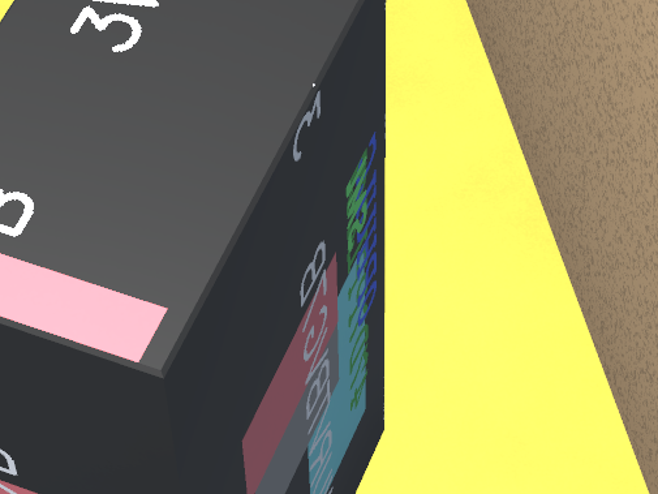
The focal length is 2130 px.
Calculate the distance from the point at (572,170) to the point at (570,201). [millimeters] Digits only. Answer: 11
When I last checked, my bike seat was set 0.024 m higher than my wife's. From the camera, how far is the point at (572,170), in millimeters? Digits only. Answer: 508
